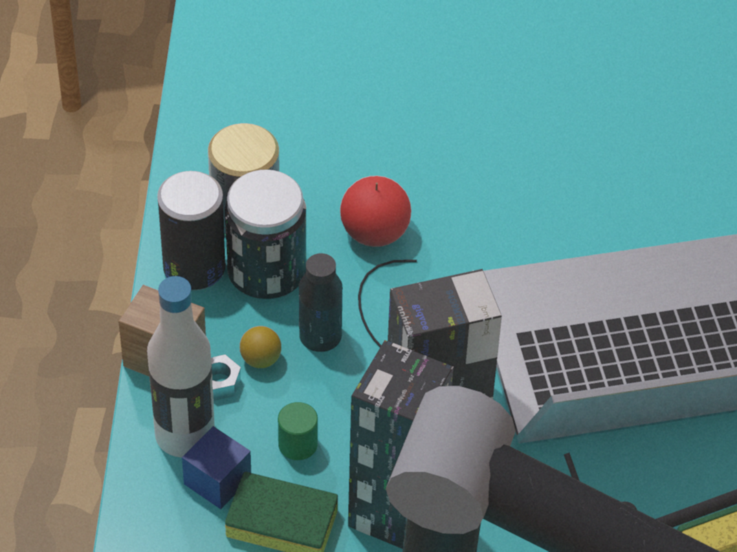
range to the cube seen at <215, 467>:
2.22 meters.
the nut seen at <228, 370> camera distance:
2.34 meters.
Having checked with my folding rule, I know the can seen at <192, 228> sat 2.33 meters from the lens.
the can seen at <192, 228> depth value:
2.33 meters.
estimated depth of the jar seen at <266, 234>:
2.33 meters.
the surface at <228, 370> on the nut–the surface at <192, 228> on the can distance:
0.15 meters.
